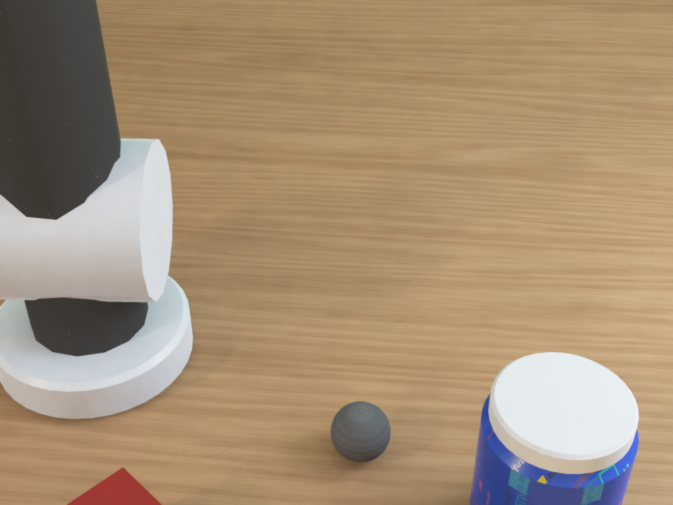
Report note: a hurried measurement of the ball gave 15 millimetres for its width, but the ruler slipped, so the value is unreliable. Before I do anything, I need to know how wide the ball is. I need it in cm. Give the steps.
Depth ≈ 63.2 cm
Endpoints: (330, 431), (390, 431)
Size in pixels = 390 - 330 = 60 px
Focal length ≈ 970 px
Real size = depth · size in pixels / focal length = 63.2 · 60 / 970 = 3.9 cm
